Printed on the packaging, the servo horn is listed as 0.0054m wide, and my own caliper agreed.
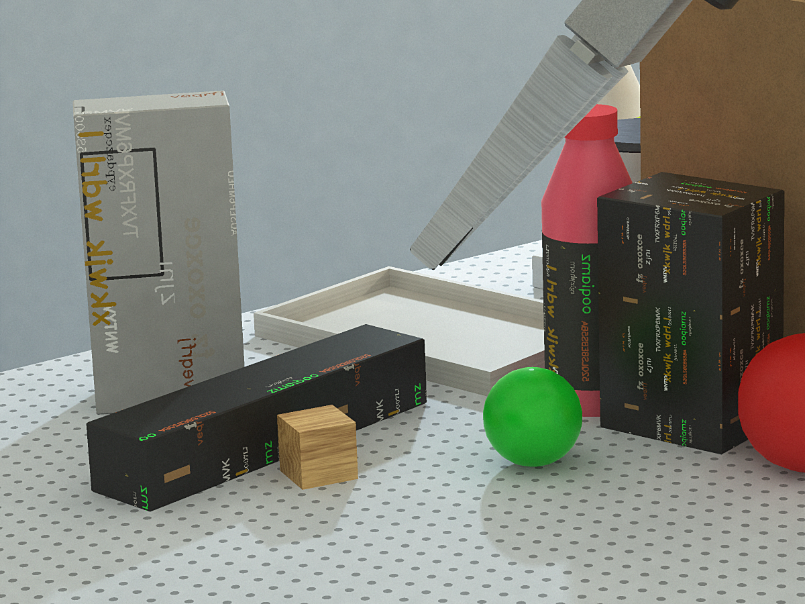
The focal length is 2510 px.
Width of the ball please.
0.05m

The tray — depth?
1.55m

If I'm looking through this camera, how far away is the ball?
1.26m

